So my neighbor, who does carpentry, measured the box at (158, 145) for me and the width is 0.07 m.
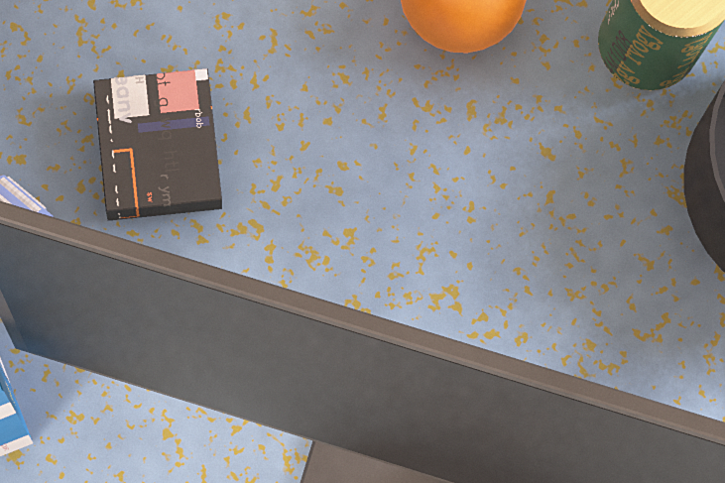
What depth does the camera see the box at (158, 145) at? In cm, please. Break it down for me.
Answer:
True size = 7.0 cm (given)
Endpoints: (100, 150), (216, 138)
Apparent size = sqrt((216 - 100)**2 + (150 - 138)**2) = 117 px
Focal length ~ 2330 px
Depth = focal length * true size / apparent size = 2330 * 7.0 / 117 = 139.4 cm
